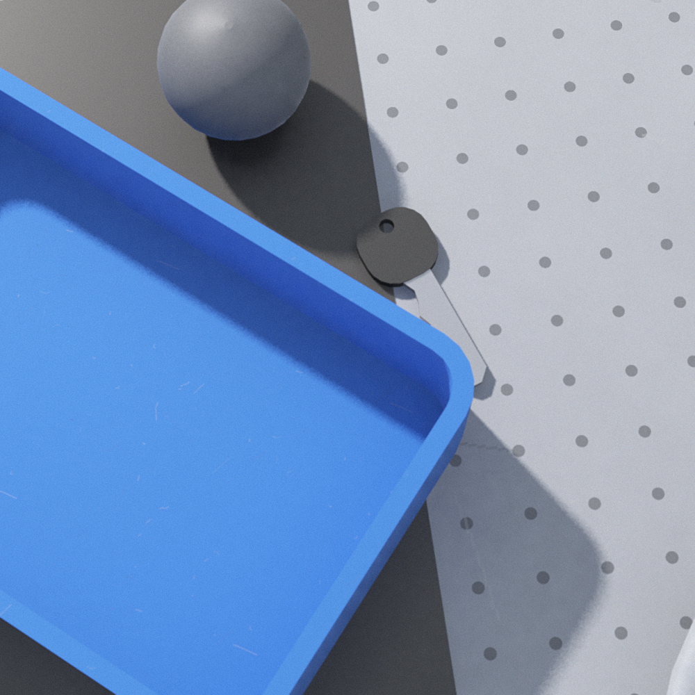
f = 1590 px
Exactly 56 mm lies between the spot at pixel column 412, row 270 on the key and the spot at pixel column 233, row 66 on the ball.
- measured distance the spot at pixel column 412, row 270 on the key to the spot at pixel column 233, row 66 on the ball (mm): 56
